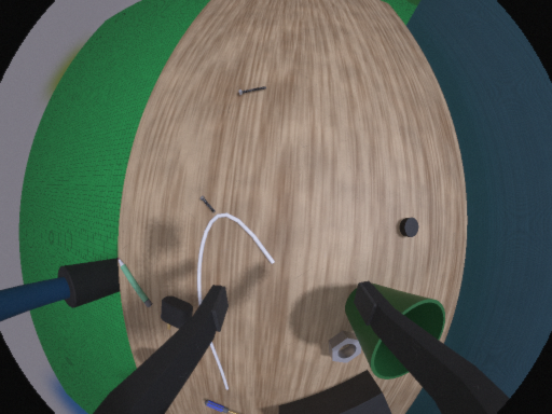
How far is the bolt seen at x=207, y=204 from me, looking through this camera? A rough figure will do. 8 inches
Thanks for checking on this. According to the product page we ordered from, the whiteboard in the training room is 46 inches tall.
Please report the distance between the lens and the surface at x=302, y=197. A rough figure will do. 8 inches
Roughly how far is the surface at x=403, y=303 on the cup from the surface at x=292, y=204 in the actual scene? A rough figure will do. 6 inches
